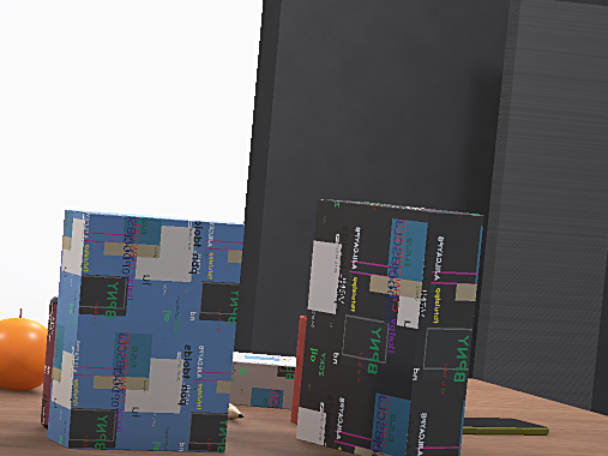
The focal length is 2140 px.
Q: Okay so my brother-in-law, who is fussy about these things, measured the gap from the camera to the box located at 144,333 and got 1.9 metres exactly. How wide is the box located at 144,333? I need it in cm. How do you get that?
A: Depth ≈ 190.0 cm (your figure)
Opposite edges: (55, 327), (234, 341)
Apparent span = sqrt((234 - 55)^2 + (341 - 327)^2) = 180 px
Physical span = depth * apparent span / focal length = 190.0 * 180 / 2140 = 16.0 cm
